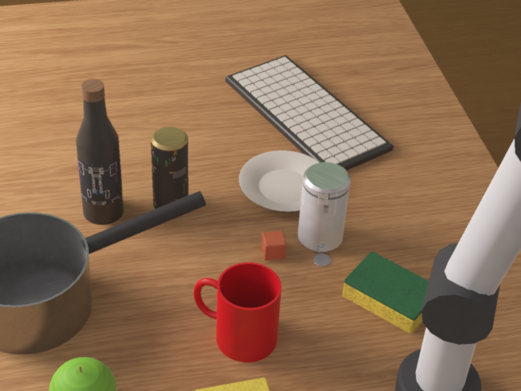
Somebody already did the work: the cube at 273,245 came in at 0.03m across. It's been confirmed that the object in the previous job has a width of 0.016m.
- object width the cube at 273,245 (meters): 0.03
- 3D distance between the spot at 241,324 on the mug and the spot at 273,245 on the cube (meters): 0.17
